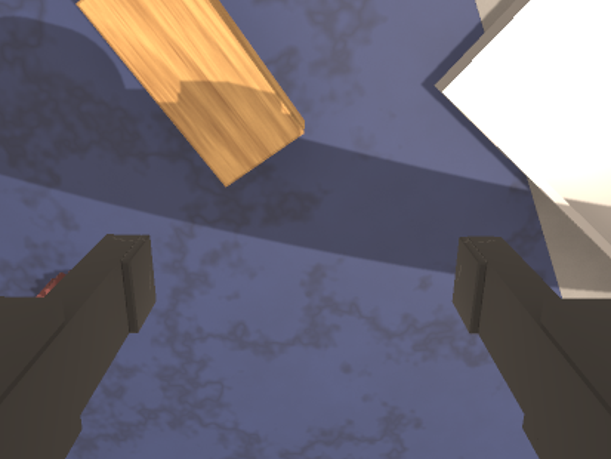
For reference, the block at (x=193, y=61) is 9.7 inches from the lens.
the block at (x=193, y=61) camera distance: 9.7 inches
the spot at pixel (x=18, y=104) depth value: 11.3 inches
